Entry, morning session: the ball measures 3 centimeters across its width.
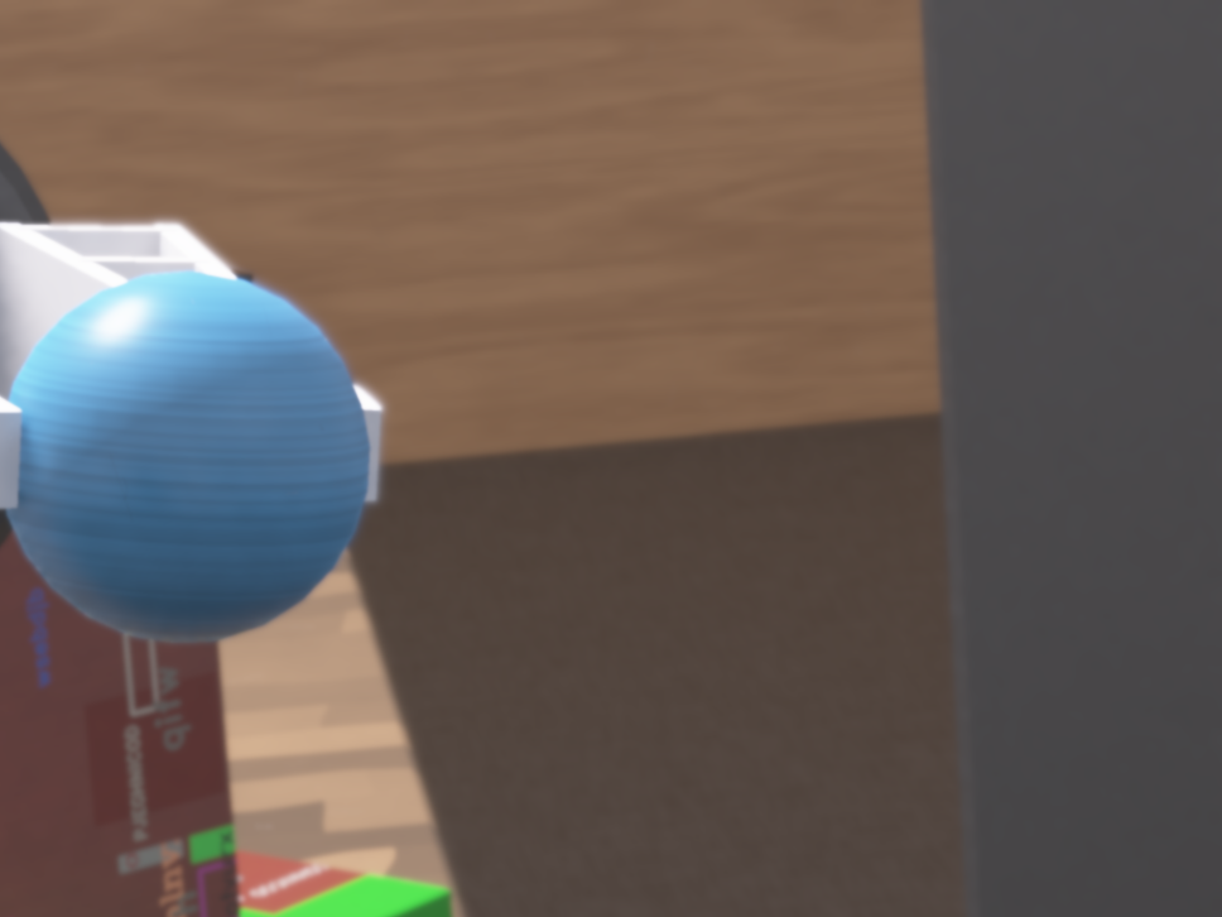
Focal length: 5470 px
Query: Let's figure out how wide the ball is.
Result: No need to estimate: it's 3 centimeters.
